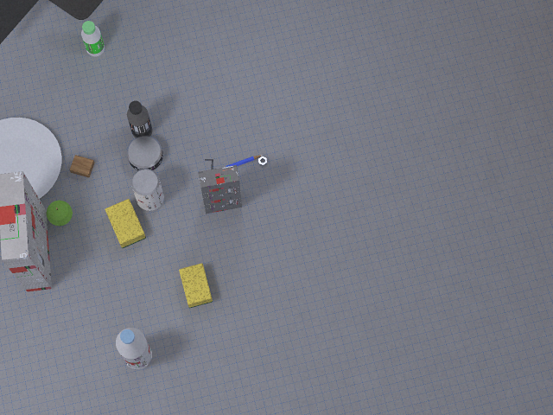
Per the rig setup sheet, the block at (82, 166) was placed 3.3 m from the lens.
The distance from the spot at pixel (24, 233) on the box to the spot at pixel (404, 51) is 1.2 m.
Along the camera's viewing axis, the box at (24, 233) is 2.9 m out.
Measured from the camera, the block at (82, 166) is 3.3 m away.
